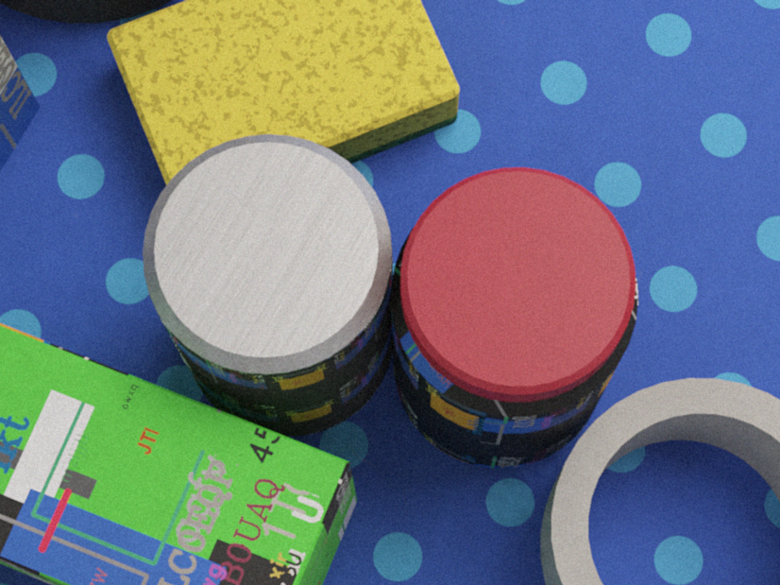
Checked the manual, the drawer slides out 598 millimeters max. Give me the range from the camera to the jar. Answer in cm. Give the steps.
Real span: about 7.3 cm
Endpoints: (392, 317), (635, 317)
Span in the image = 635 - 392 = 243 px
Focal length: about 1750 px
Depth = focal length * real span / span in the image = 1750 * 7.3 / 243 = 52.6 cm
